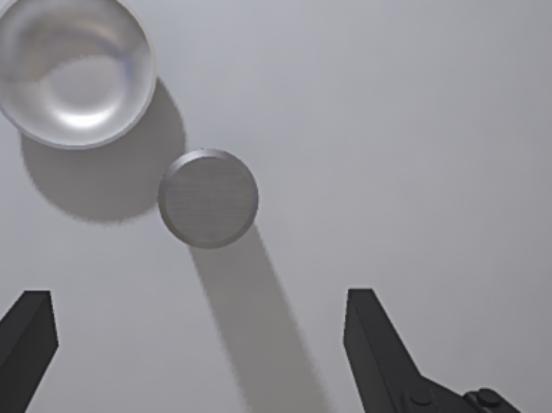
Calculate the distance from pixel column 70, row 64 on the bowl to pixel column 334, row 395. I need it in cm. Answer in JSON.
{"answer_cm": 33.2}

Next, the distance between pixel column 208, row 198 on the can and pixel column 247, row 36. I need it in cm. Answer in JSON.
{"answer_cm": 18.1}

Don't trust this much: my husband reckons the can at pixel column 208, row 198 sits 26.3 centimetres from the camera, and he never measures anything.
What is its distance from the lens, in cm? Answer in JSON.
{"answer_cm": 26.7}

